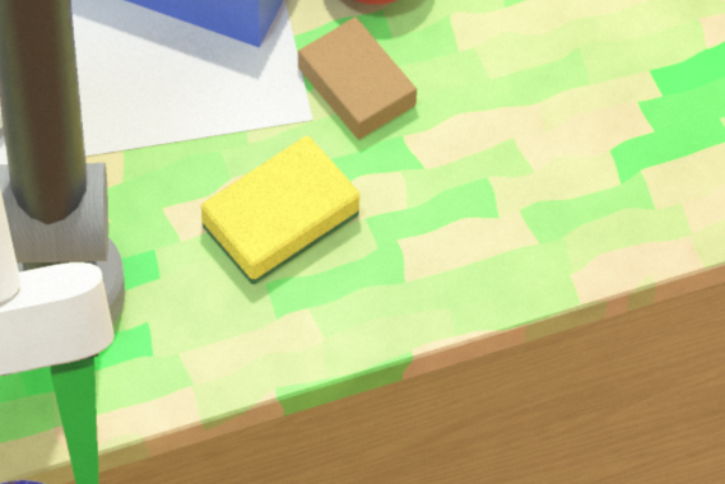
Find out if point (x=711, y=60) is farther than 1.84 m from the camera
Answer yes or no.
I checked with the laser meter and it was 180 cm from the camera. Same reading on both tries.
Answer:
No
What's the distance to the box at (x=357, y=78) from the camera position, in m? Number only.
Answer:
1.76
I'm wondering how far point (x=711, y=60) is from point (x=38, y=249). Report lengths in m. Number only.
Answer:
0.48
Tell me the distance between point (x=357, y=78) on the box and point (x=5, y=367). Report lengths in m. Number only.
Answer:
0.54
